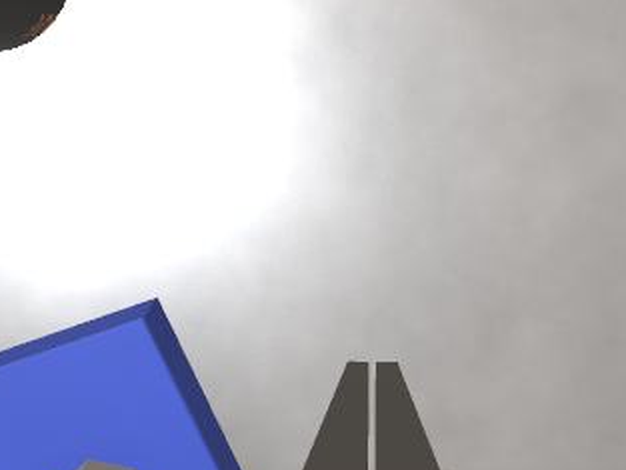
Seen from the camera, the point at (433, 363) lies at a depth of 30cm.
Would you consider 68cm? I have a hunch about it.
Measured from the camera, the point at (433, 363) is 30cm away.
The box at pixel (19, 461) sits 30cm from the camera.
